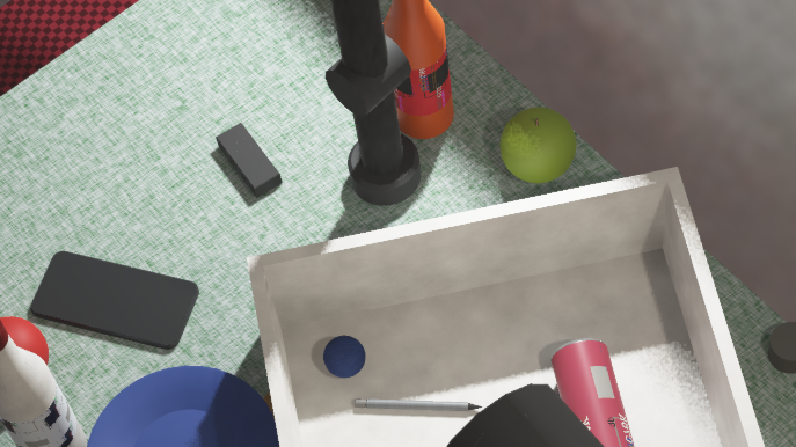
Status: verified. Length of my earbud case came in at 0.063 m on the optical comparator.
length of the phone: 0.16 m
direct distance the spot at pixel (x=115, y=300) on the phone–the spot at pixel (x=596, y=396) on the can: 0.49 m
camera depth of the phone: 1.82 m
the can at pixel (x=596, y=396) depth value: 1.67 m
